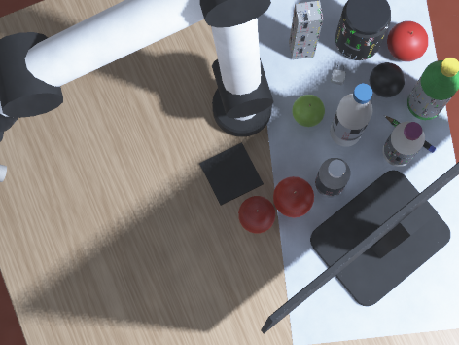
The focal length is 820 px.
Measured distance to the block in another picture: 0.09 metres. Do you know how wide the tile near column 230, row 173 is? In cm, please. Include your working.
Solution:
Distance from the camera ≈ 153.3 cm
Edge pixels: (210, 184), (252, 163)
Span in pixels = √((252 - 210)² + (184 - 163)²) = 47 px
Real span = distance from the camera × span in pixels / focal length = 153.3 × 47 / 820 = 8.8 cm
